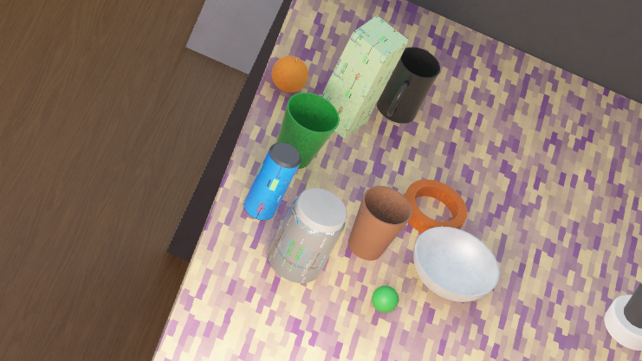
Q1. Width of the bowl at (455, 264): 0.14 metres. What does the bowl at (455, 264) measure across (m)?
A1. 0.14 metres

